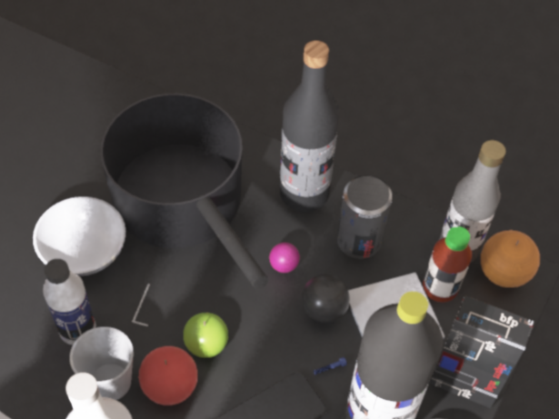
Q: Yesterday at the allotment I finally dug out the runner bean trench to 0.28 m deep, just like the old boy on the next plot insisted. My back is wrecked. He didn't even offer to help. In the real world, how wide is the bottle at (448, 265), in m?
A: 0.05 m
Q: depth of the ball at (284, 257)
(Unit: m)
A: 1.3 m
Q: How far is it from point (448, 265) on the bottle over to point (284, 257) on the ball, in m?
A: 0.23 m
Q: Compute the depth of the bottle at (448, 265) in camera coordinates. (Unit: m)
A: 1.23 m
